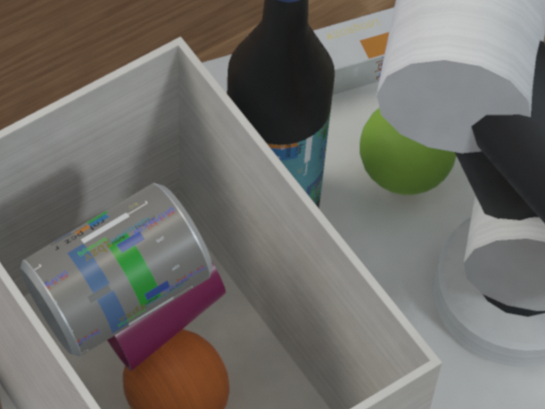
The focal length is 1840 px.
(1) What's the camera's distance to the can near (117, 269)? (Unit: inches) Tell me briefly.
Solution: It's 46.8 in away.
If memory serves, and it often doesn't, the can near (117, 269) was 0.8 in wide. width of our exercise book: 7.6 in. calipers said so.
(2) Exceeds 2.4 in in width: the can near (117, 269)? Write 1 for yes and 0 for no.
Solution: 1
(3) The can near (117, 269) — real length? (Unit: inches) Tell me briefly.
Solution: Estimated 4.6 in.
